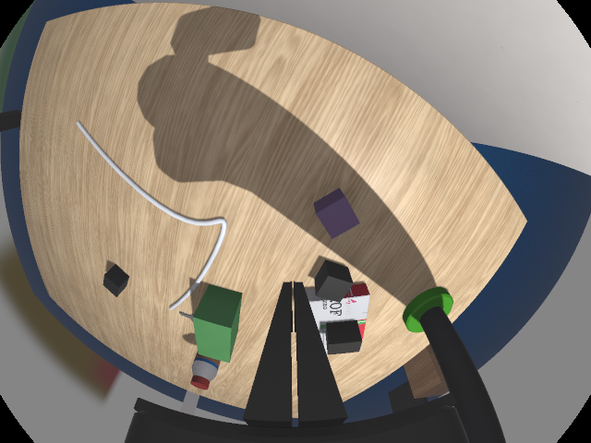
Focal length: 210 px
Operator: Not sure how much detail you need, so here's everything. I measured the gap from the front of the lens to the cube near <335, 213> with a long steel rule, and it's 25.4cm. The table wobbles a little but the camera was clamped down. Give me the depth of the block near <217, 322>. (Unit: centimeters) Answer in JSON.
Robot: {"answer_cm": 28.7}
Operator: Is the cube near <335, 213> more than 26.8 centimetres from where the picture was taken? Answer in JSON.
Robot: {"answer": false}
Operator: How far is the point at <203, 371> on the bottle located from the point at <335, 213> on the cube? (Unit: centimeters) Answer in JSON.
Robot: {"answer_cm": 40.9}
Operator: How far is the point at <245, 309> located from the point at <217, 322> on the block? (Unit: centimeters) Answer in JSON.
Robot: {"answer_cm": 9.7}
